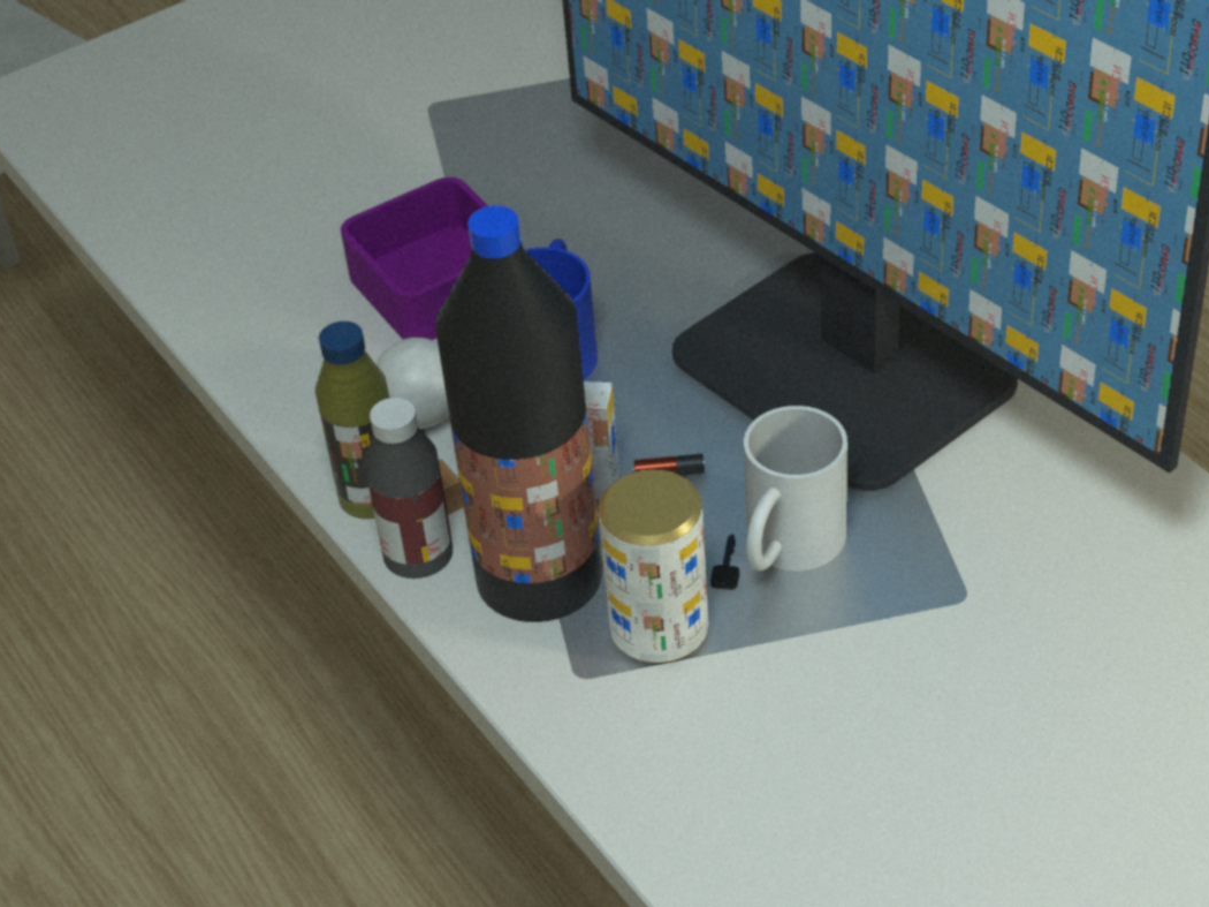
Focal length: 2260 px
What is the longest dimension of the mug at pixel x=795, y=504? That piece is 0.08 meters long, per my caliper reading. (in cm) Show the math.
Actual size: about 8.0 cm (as stated)
Answer: 8.0 cm
